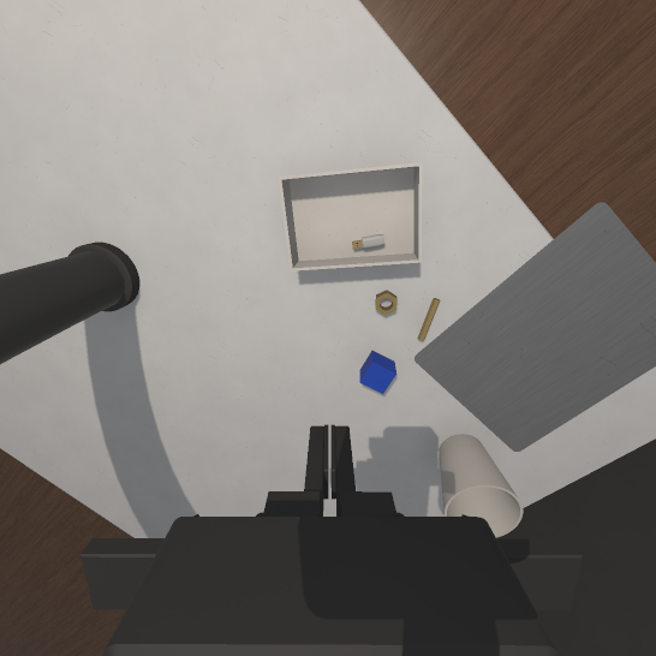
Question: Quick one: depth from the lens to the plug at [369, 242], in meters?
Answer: 0.41 m

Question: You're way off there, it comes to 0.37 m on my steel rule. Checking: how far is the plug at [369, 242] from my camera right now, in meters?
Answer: 0.37 m

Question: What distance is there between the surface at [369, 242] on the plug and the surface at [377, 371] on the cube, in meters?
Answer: 0.15 m

